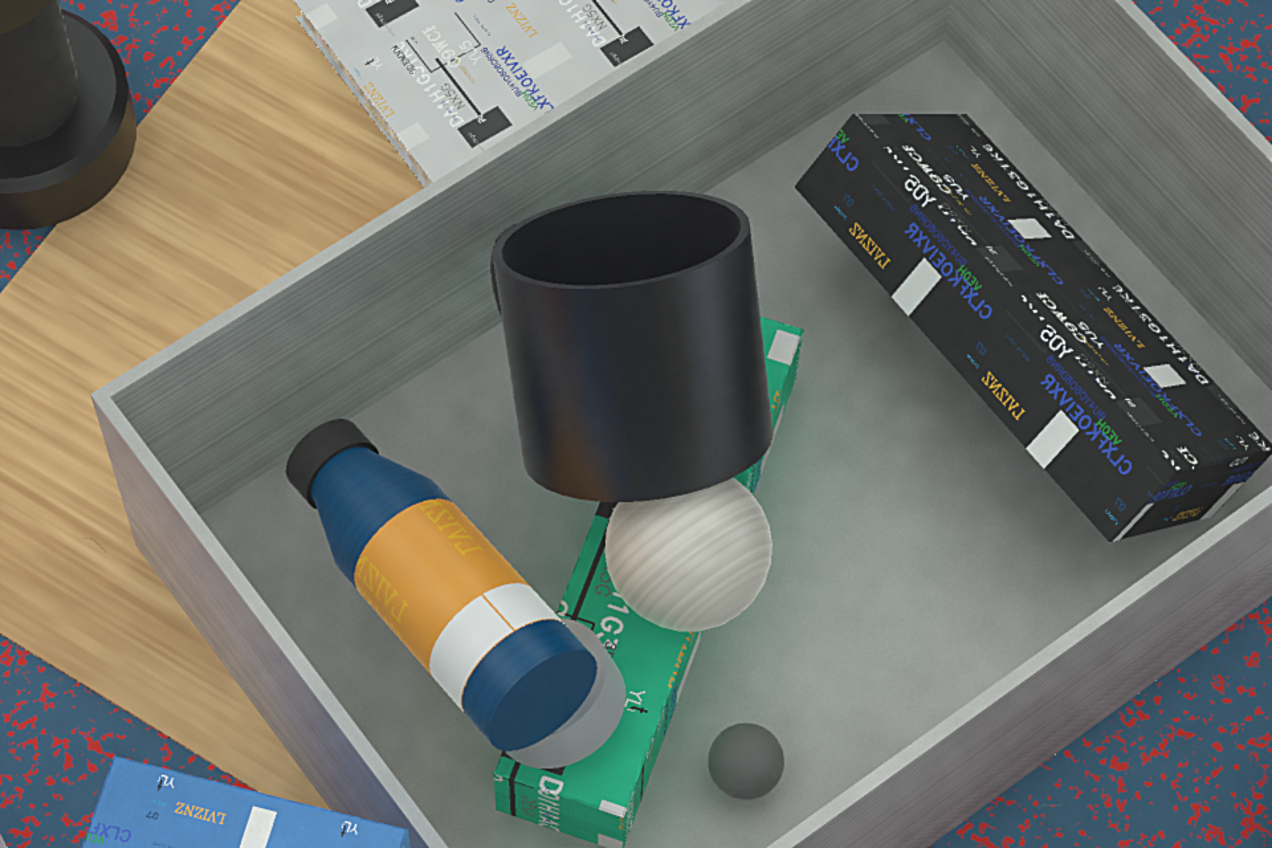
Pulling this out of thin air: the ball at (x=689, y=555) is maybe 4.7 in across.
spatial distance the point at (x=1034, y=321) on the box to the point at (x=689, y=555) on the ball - 6.1 in
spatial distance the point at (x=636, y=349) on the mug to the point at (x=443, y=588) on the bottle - 3.9 in
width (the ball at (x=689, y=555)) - 2.2 in
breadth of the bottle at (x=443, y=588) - 1.7 in
